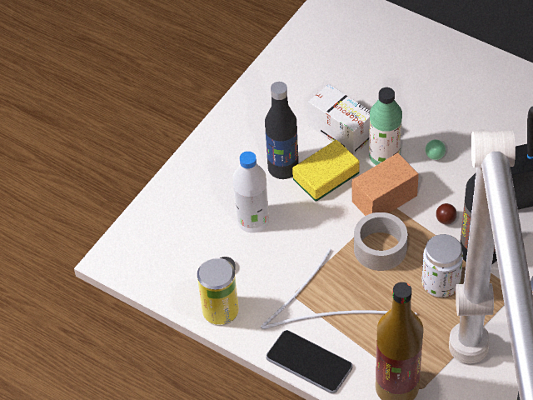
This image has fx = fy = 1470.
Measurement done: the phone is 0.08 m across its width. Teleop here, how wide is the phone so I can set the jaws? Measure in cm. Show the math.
Real size = 8.0 cm (given)
So the width is 8.0 cm.
